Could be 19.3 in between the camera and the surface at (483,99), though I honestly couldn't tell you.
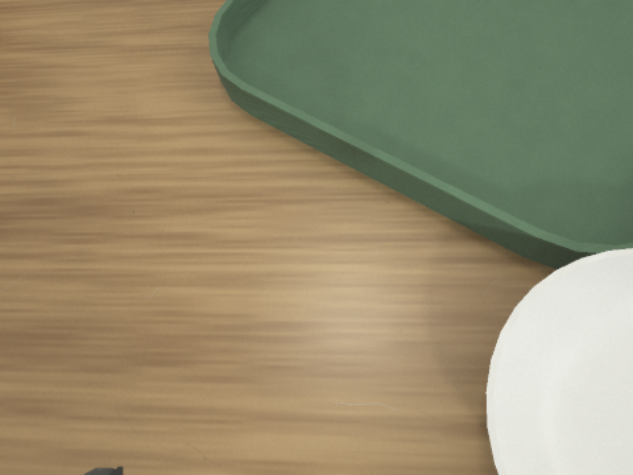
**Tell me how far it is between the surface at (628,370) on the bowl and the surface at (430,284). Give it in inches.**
3.9 in

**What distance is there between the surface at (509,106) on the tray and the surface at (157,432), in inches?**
10.6 in

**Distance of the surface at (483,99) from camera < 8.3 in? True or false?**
false

